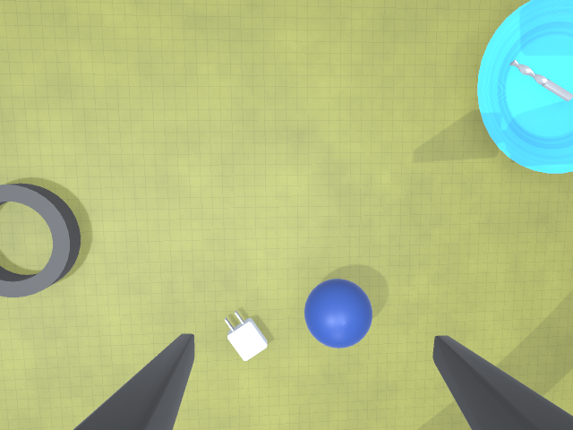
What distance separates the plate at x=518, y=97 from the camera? 421mm
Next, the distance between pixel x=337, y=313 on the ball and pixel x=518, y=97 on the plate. 289mm
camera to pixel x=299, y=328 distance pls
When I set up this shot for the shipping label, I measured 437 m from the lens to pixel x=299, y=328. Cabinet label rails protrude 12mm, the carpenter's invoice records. 437 m can't be right. It looks like about 437mm.
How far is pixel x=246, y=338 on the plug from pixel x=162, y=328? 89mm
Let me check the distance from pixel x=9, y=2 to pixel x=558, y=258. 611mm
